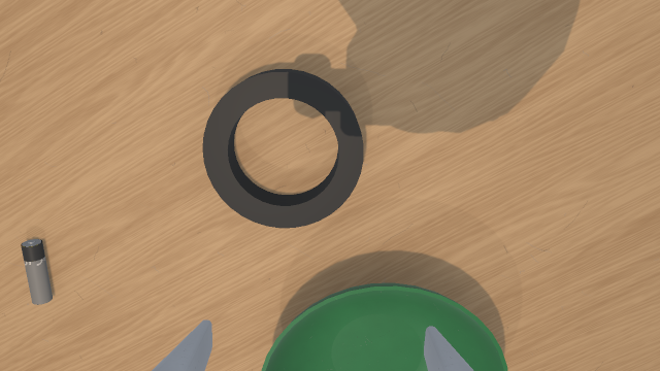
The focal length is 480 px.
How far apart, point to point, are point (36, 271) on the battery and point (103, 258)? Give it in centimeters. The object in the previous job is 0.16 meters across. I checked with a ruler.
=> about 4.8 centimetres
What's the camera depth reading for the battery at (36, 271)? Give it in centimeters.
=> about 36.6 centimetres
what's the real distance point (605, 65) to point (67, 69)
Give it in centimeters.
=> about 37.4 centimetres
